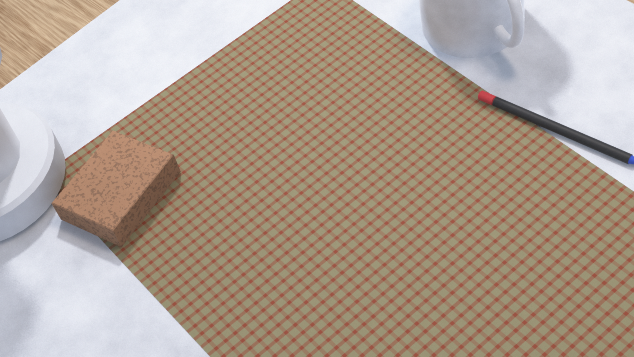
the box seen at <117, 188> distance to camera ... 876 mm
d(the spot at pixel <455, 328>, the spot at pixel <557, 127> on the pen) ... 195 mm
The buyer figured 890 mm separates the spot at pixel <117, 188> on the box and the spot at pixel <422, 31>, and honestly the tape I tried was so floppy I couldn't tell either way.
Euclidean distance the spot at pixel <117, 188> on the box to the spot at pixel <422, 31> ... 304 mm
